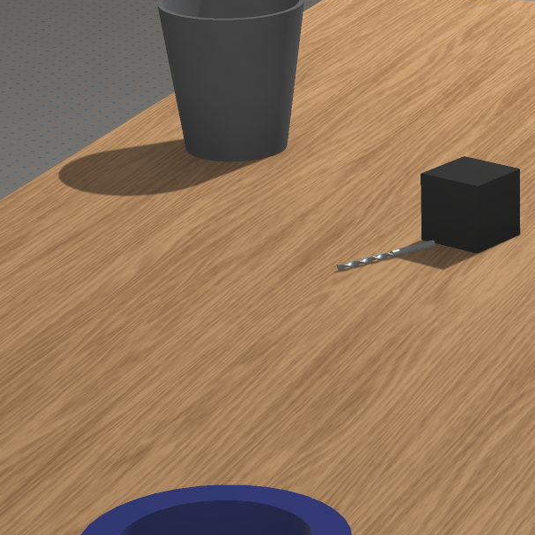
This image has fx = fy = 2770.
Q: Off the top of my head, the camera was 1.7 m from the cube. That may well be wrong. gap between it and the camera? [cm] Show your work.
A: Real span ≈ 5.2 cm
Opposite edges: (421, 204), (519, 204)
Span in pixels = 519 − 421 = 98 px
Distance = focal length × real span ÷ span in pixels = 2770 × 5.2 ÷ 98 = 147.0 cm
